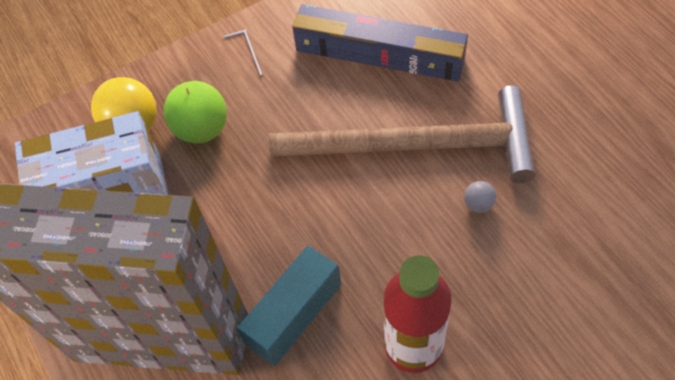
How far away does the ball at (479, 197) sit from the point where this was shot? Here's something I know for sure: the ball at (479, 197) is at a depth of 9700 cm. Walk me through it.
9700 cm can't be right, so I'll go by the picture.
True size ~ 3.2 cm
Endpoints: (464, 197), (495, 197)
Apparent size = 495 - 464 = 31 px
Focal length ~ 730 px
Distance = focal length * true size / apparent size = 730 * 3.2 / 31 = 75.4 cm
